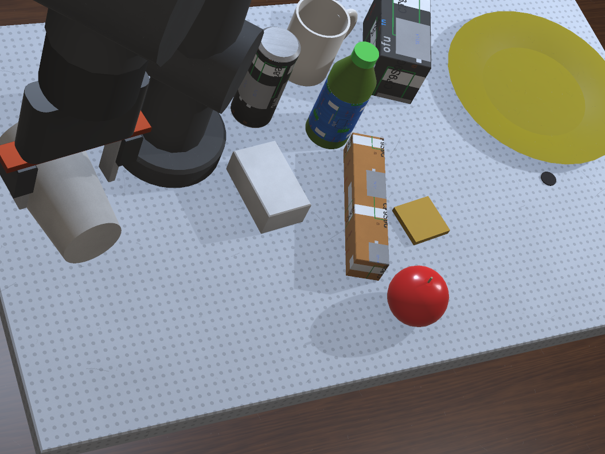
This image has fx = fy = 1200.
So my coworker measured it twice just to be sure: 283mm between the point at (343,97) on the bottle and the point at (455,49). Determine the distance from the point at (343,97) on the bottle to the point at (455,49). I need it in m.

According to the information above, 0.283 m.

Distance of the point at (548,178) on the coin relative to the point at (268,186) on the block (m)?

I get 0.406 m.

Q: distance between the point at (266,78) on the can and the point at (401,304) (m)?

I get 0.305 m.

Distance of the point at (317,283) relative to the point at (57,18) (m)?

I get 0.644 m.

